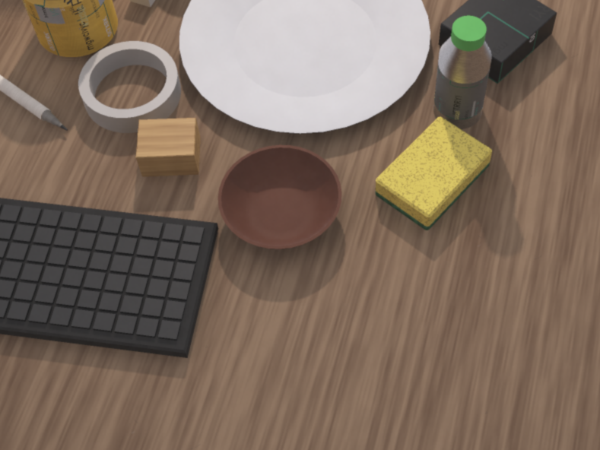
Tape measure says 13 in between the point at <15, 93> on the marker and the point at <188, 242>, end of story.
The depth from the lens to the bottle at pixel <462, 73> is 45 in.
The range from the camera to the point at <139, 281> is 44 in.
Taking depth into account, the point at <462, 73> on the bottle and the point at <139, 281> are 18 in apart.
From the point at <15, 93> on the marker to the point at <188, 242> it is 13 in.
